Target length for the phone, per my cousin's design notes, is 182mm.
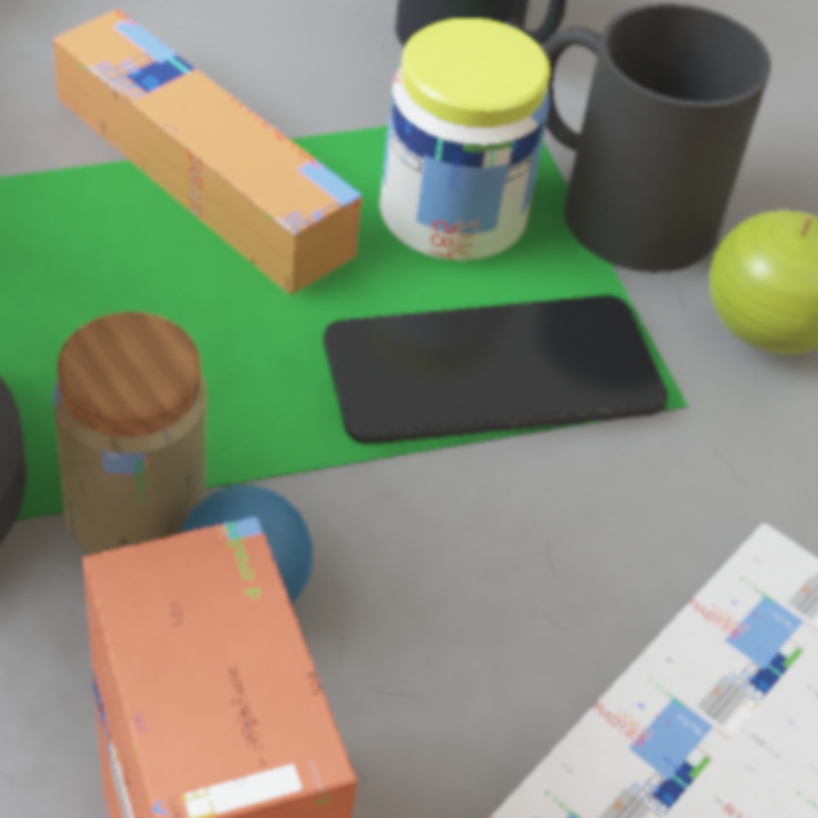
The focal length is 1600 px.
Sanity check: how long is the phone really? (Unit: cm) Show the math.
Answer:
Distance ~ 76.5 cm
Opposite edges: (332, 384), (649, 352)
Size in pixels = sqrt((649 - 332)**2 + (384 - 352)**2) = 319 px
Real size = distance * size in pixels / focal length = 76.5 * 319 / 1600 = 15.3 cm
